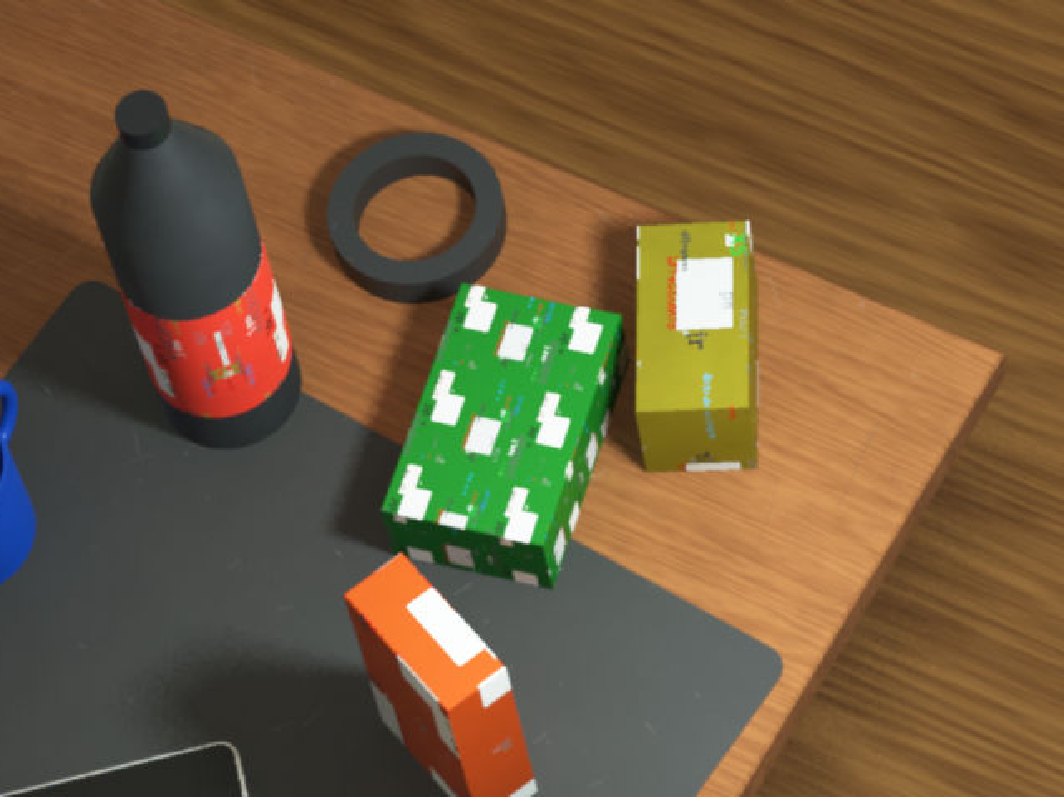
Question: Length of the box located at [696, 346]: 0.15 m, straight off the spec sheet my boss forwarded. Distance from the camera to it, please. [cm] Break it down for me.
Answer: True size = 15.0 cm (given)
Edge pixels: (696, 223), (696, 469)
Size in the image = 469 - 223 = 246 px
Focal length ~ 4940 px
Depth = focal length * true size / size in the image = 4940 * 15.0 / 246 = 301.2 cm
